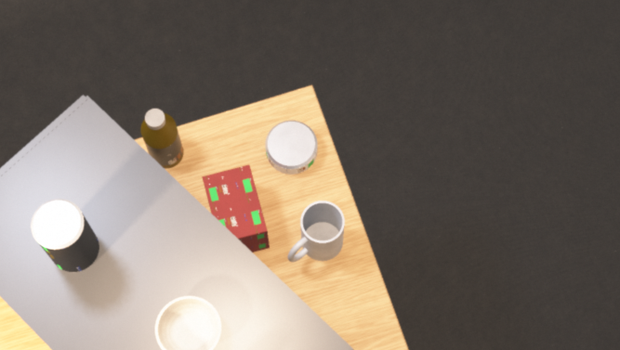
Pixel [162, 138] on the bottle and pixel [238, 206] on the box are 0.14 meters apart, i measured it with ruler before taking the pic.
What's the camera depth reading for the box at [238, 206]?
around 1.63 meters
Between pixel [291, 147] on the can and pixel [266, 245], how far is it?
around 0.15 meters
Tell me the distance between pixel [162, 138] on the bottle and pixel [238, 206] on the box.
0.14 meters
